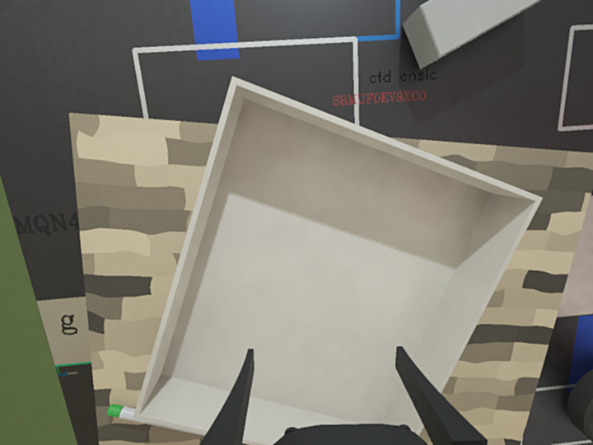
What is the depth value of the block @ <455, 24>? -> About 19.9 cm
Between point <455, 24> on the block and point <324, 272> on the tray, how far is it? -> About 20.2 cm
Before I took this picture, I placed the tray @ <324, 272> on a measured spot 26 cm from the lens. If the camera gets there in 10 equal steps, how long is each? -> 2.6 cm
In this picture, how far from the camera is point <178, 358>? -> About 26.9 cm
